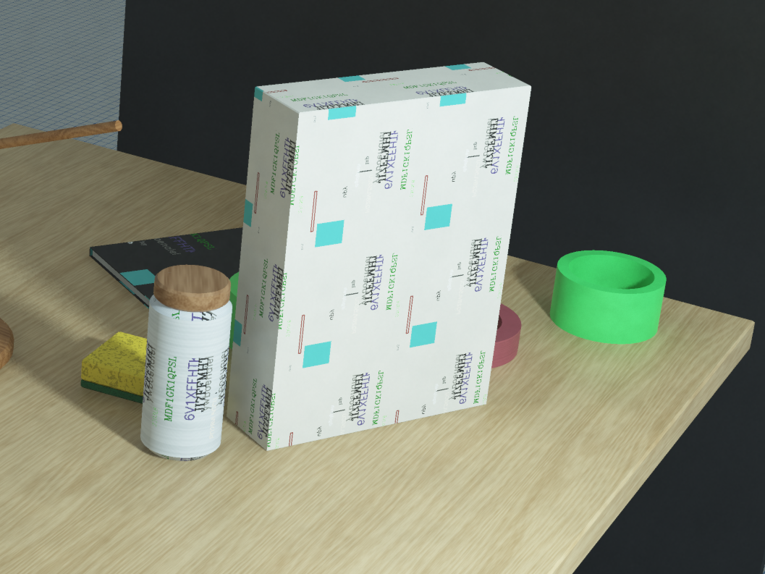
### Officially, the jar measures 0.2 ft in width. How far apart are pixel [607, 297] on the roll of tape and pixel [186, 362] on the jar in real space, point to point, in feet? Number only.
1.5

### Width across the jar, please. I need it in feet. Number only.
0.2

